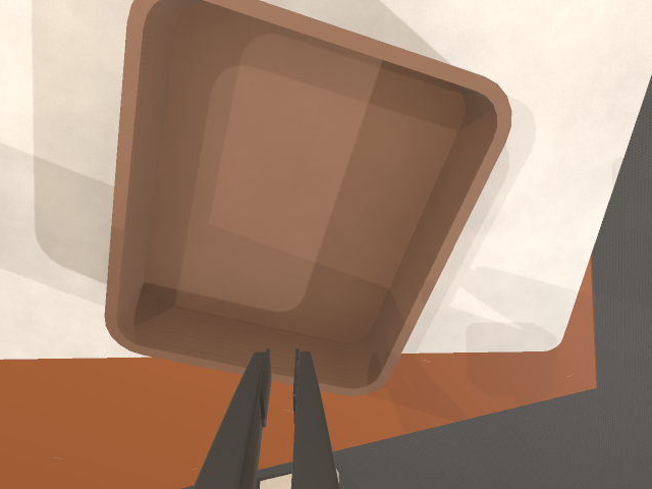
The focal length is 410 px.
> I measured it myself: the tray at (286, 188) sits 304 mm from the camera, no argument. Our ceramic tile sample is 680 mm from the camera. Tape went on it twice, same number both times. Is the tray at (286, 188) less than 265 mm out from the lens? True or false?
False.
